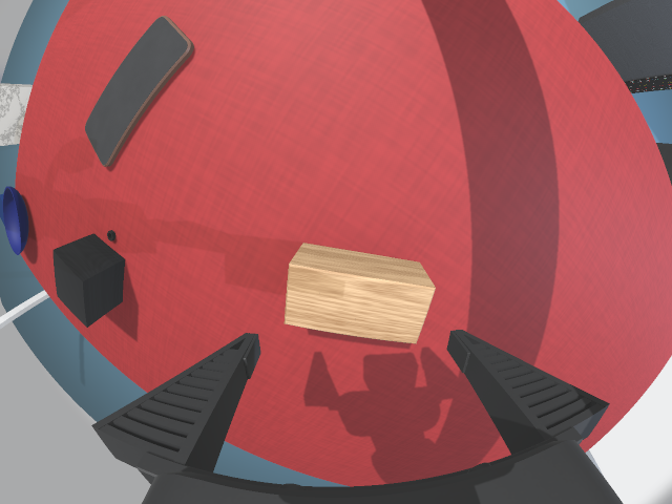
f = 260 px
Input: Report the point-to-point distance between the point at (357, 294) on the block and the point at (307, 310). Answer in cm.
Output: approx. 3.2cm
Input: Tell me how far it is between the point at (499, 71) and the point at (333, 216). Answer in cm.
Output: approx. 17cm
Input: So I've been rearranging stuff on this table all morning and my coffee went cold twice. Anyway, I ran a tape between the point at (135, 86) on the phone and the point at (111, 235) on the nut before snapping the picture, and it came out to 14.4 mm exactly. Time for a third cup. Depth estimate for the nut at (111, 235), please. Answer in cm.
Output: approx. 19.4cm
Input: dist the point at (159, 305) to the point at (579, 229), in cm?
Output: approx. 40.7cm
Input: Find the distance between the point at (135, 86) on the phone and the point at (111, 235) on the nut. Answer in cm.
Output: About 14.4cm, going by the photo. Is 14.4 mm a typo?
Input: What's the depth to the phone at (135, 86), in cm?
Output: approx. 14.6cm
